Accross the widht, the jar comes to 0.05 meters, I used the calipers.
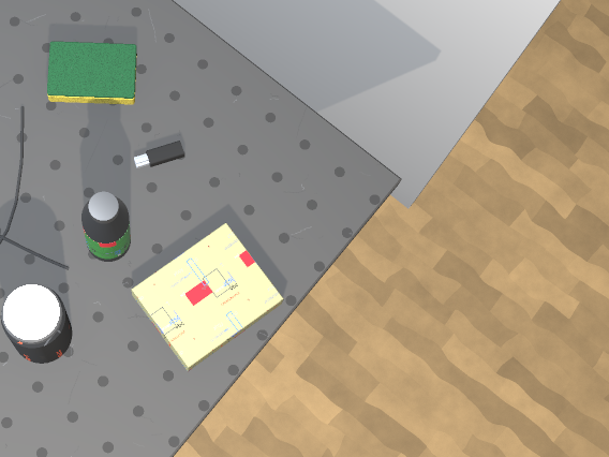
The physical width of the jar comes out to 0.05 meters.
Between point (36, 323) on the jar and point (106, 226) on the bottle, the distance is 0.1 meters.
